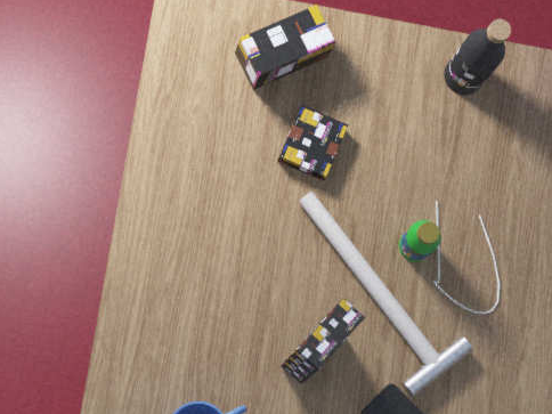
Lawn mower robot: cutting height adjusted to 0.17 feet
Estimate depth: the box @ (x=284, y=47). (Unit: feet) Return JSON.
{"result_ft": 8.8}
